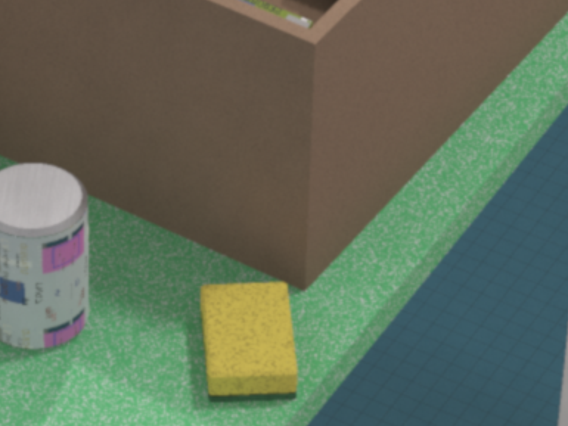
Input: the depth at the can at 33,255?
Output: Roughly 8.2 ft.
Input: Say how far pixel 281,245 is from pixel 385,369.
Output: Estimated: 4.2 ft.
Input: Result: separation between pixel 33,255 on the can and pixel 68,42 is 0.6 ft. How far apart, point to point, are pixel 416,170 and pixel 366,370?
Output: Straight line: 4 ft.
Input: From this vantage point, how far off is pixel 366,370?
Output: The camera is 13 ft from pixel 366,370.
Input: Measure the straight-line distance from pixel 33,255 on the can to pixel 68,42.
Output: It comes to 0.6 ft.
